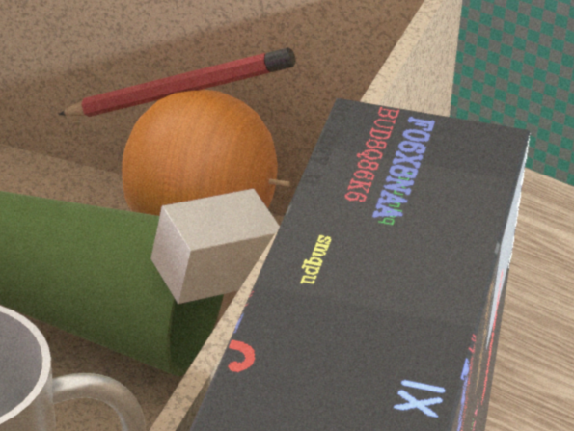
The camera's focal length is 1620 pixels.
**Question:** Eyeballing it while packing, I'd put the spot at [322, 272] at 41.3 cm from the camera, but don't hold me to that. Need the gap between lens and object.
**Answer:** The spot at [322, 272] sits about 37.7 cm away.

